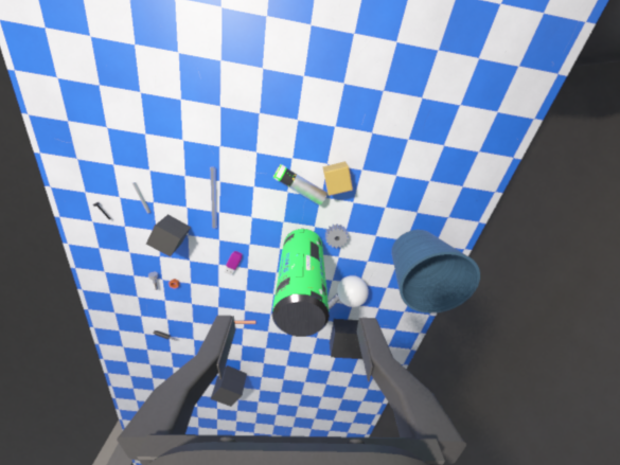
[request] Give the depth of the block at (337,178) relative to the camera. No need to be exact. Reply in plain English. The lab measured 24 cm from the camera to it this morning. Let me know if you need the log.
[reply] That's 24 cm.
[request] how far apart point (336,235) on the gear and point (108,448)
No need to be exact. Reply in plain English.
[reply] 140 cm
